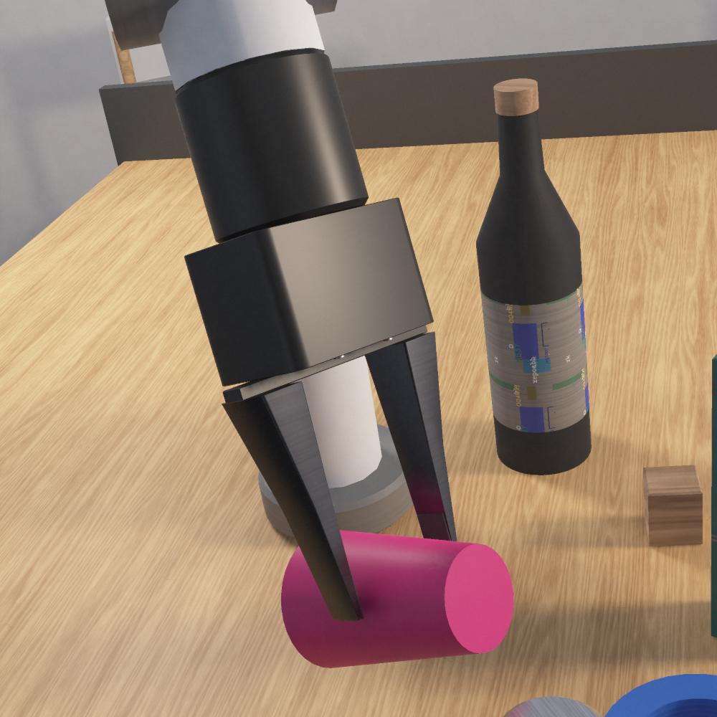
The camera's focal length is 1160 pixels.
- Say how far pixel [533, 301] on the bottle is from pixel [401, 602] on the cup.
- 14.3 inches
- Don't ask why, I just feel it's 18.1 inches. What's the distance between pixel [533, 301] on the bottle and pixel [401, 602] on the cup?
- 14.3 inches
